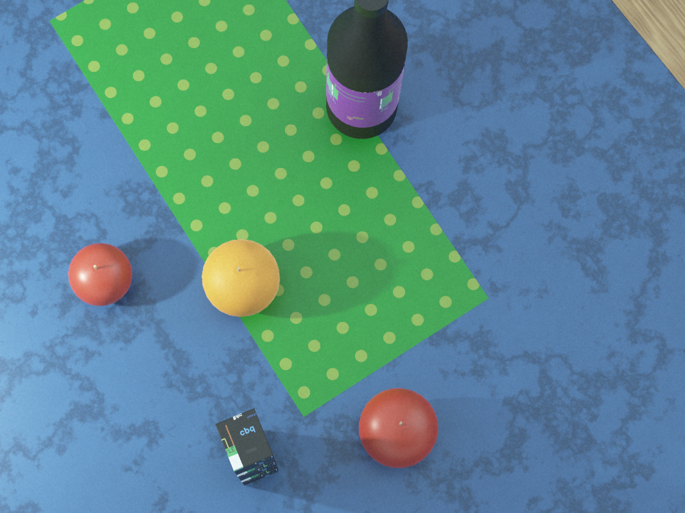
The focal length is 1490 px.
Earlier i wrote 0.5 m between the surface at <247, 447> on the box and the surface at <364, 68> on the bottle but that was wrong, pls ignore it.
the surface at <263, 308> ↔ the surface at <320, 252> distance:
0.1 m
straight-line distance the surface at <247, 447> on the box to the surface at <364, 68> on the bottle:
0.4 m
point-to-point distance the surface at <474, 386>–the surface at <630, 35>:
0.4 m
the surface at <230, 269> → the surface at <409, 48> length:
0.3 m
